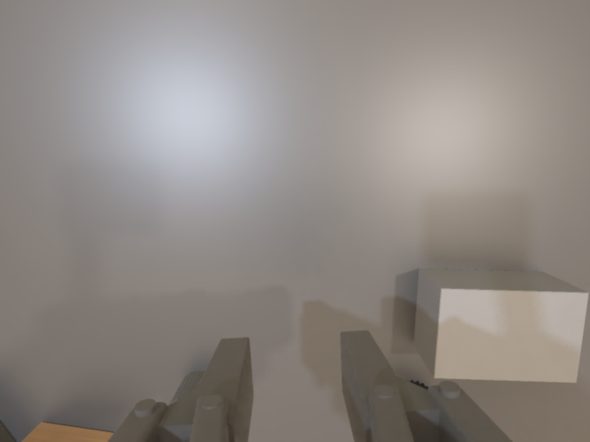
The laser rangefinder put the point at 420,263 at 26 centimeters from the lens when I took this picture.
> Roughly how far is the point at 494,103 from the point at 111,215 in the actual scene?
About 25.6 centimeters.
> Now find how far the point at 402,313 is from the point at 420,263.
About 3.6 centimeters.
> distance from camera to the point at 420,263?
26 centimeters.
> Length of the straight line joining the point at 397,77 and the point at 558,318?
About 16.8 centimeters.
